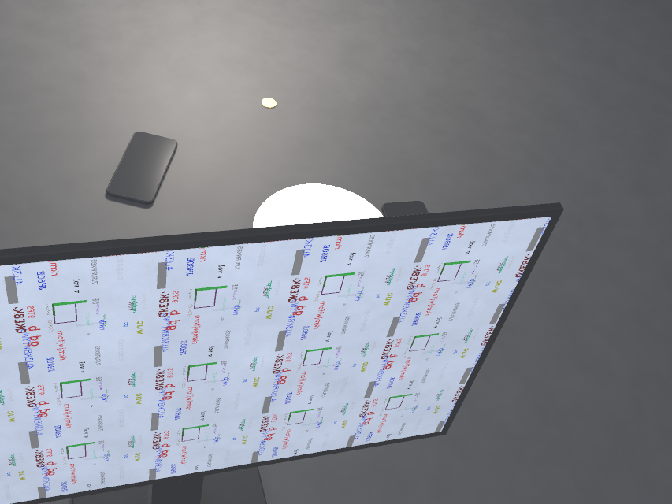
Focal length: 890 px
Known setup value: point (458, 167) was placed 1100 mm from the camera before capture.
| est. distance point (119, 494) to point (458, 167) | 580 mm. |
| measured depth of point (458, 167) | 1100 mm. |
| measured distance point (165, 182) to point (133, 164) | 42 mm. |
